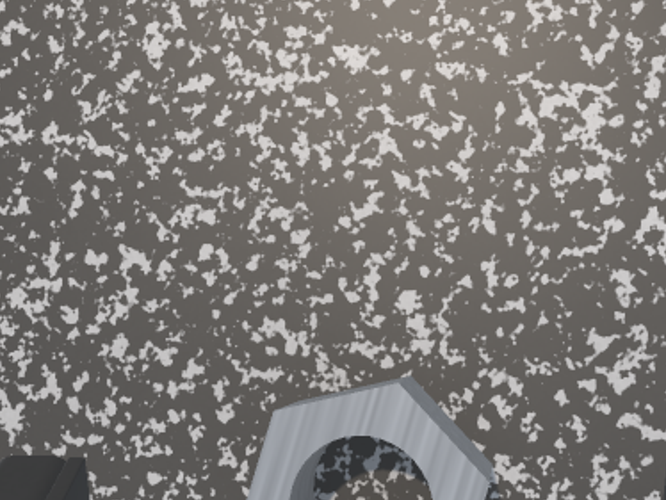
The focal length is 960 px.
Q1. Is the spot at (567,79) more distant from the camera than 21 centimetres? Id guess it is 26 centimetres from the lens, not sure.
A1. no

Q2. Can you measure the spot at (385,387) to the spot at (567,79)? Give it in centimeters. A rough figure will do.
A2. about 6 centimetres

